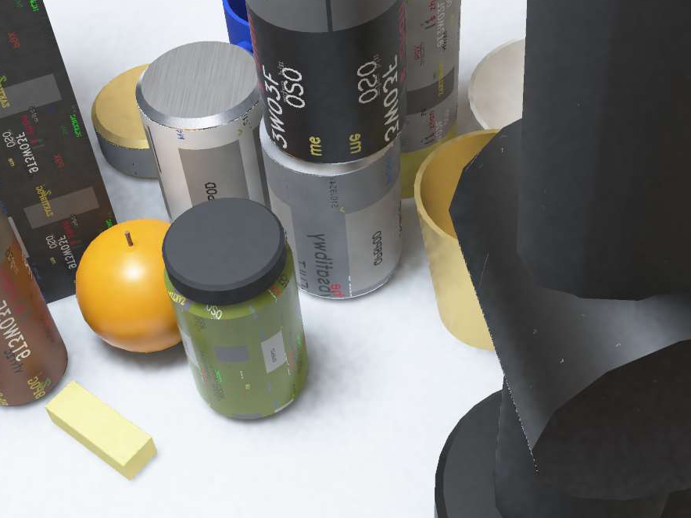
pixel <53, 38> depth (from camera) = 48 cm
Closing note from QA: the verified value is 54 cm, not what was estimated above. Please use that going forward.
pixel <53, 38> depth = 54 cm
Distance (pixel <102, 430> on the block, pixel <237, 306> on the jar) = 13 cm
